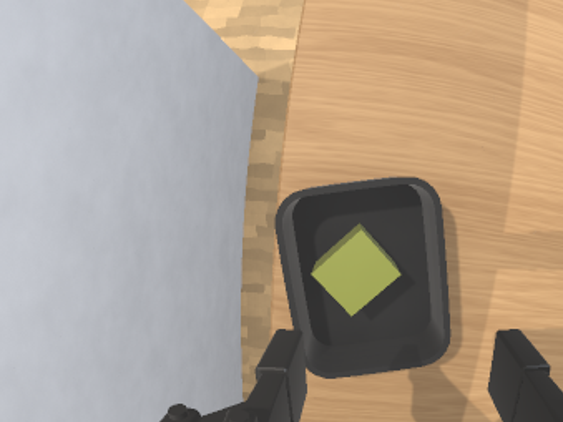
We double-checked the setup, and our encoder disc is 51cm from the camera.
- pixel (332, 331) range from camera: 28cm.
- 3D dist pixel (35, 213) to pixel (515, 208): 37cm.
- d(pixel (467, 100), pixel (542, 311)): 18cm.
